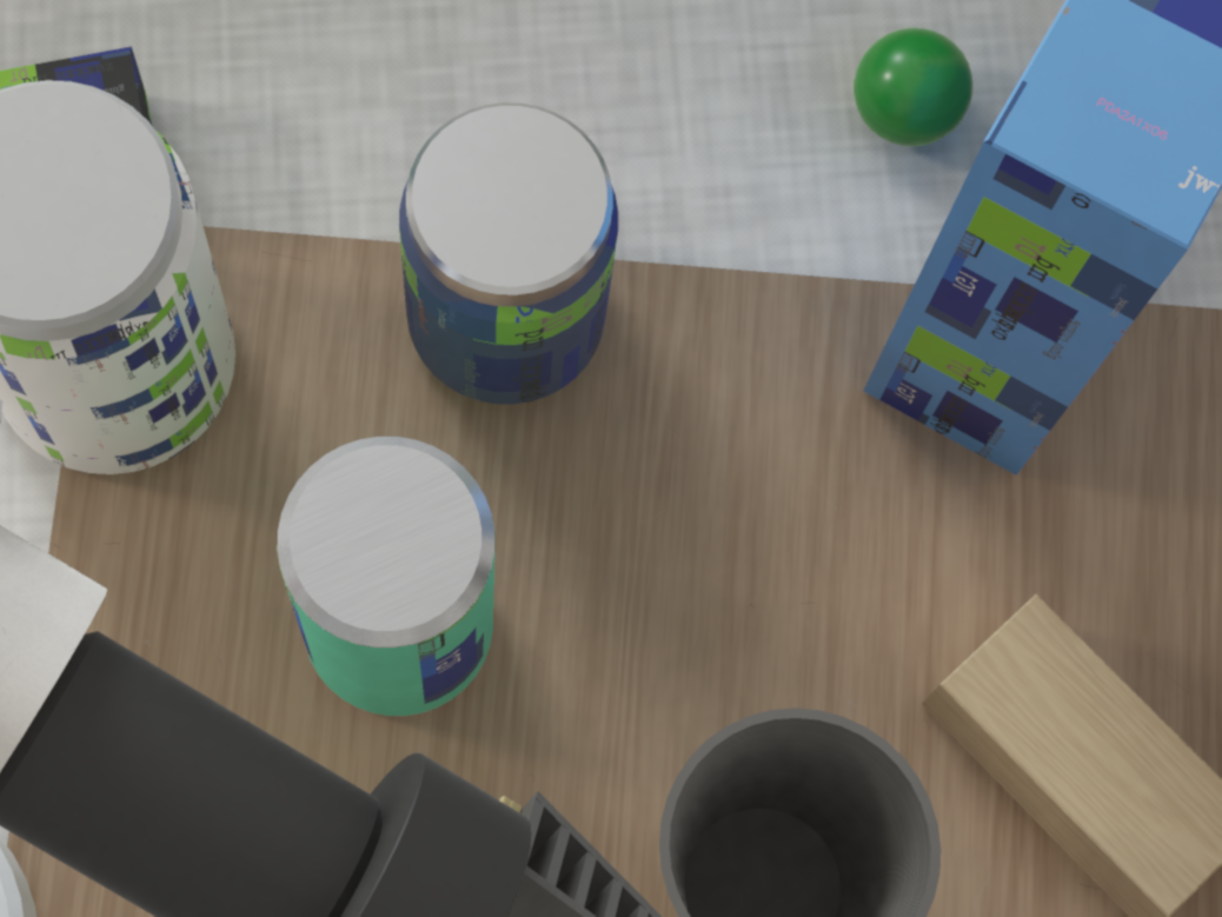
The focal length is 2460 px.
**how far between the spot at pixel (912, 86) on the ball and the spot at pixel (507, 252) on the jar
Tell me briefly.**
Around 0.19 m, point to point.

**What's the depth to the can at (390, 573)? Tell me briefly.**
Close to 0.74 m.

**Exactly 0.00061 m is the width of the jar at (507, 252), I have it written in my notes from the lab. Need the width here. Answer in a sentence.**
It looks closer to 0.07 m, so I'd double-check that 0.00061 m.

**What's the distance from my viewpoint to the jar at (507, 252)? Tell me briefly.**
Depth: 0.78 m.

